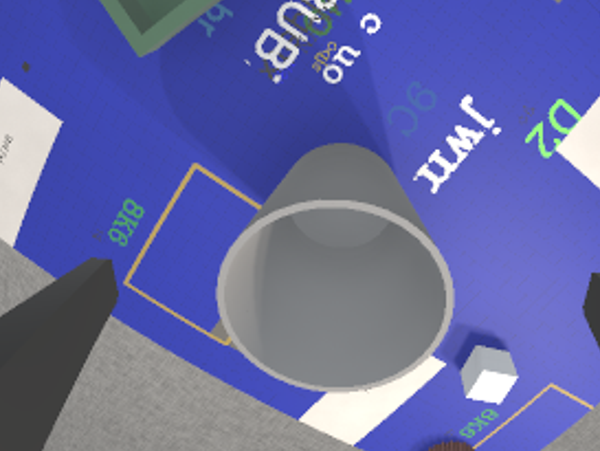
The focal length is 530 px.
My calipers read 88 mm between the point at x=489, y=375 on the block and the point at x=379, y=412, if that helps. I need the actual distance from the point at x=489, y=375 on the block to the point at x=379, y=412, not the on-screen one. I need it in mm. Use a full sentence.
As the crow flies, the point at x=489, y=375 on the block to the point at x=379, y=412 is 88 mm.

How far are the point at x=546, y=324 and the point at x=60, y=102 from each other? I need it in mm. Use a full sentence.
The direct distance between the point at x=546, y=324 and the point at x=60, y=102 works out to 314 mm.

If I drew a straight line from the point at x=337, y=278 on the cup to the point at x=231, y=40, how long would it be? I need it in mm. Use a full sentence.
The segment joining the point at x=337, y=278 on the cup and the point at x=231, y=40 has a length of 128 mm.

